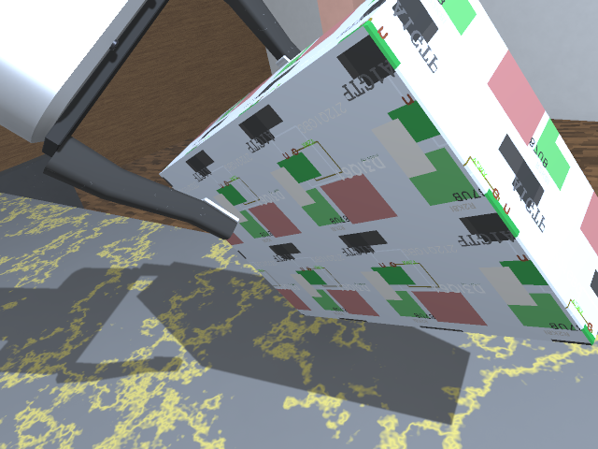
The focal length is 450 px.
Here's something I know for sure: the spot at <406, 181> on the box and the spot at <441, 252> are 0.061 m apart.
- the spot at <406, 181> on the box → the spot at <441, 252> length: 0.061 m
